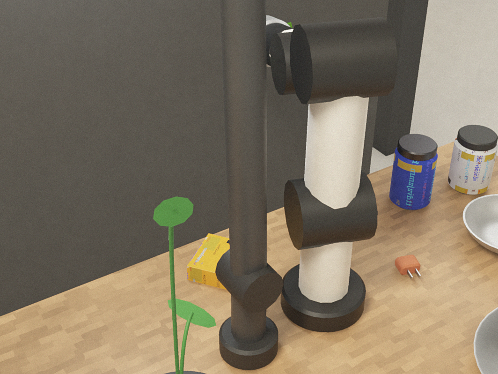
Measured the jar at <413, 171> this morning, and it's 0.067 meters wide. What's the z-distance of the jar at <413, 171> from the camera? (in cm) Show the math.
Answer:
Actual size = 6.7 cm (from the question)
Edge pixels: (392, 168), (434, 175)
Size in pixels = √((434 - 392)² + (175 - 168)²) = 43 px
Focal length ≈ 760 px
Depth = focal length × actual size / size in pixels = 760 × 6.7 / 43 = 118.4 cm
